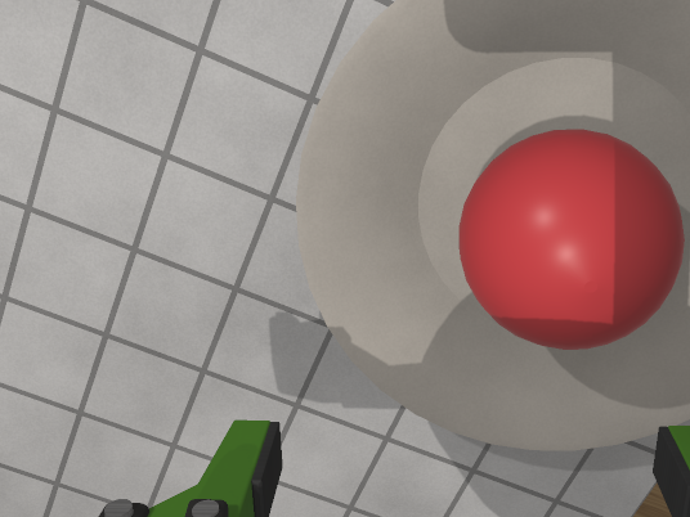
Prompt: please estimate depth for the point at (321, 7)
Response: 0.208 metres

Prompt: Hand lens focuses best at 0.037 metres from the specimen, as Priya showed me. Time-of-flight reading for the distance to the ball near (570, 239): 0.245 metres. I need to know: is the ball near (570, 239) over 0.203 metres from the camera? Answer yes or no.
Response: yes

